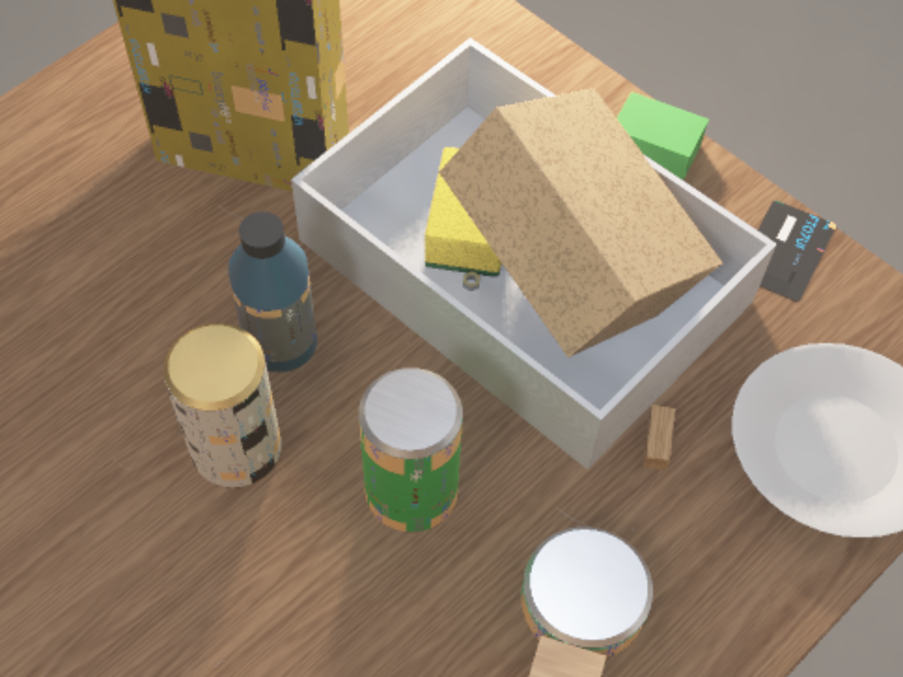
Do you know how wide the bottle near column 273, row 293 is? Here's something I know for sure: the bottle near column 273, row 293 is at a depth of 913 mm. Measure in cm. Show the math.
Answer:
Distance from the camera = 91.3 cm (as stated)
Opposite edges: (233, 299), (308, 284)
Size in pixels = sqrt((308 - 233)^2 + (299 - 284)^2) = 76 px
Focal length: about 1260 px
Real size = distance from the camera * size in pixels / focal length = 91.3 * 76 / 1260 = 5.5 cm
